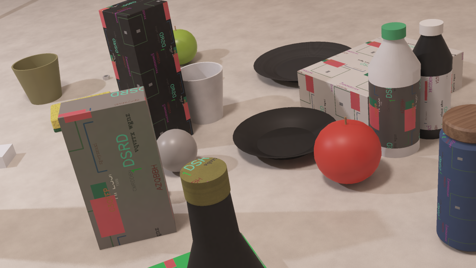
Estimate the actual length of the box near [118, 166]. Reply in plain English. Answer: The longest visible dimension of the box near [118, 166] is 18.2 cm.
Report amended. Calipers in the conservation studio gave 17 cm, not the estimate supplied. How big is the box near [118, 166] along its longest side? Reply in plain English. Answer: The overall length of the box near [118, 166] works out to 17 cm.
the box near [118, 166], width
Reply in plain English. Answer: The true width of the box near [118, 166] is 8.8 cm.
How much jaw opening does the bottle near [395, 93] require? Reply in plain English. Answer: The physical width of the bottle near [395, 93] comes out to 6 cm.
